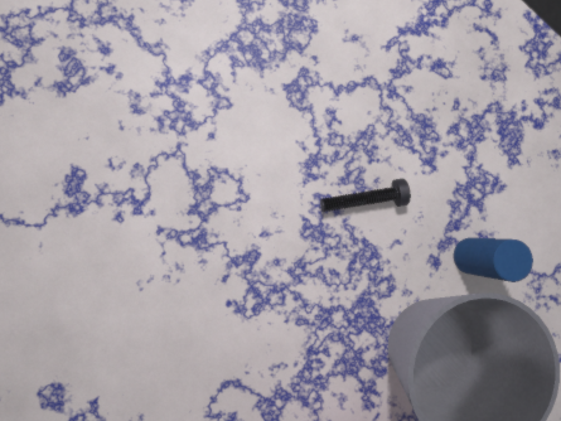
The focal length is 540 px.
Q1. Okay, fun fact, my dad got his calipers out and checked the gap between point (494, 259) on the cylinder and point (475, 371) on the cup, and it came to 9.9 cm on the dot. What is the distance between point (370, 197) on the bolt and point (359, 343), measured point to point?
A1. 10.9 cm

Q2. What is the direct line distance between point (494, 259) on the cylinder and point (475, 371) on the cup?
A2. 9.9 cm

